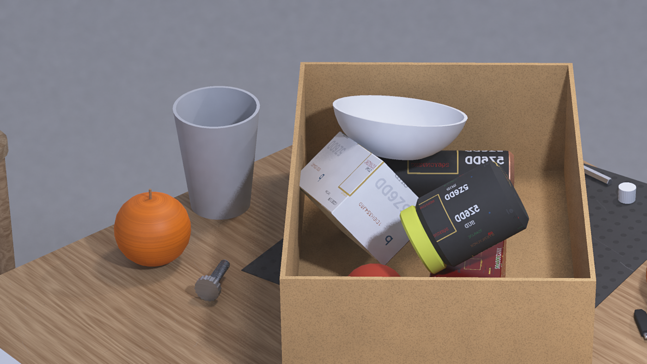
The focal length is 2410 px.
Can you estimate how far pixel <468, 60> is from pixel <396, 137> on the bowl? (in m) 2.4 m
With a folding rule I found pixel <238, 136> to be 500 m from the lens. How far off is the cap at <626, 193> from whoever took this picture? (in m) 2.3 m
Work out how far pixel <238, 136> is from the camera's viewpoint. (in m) That 500 m doesn't fit this picture. I'd estimate 2.2 m.
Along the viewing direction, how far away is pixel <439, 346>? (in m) 2 m
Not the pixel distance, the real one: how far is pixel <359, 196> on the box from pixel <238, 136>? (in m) 0.2 m
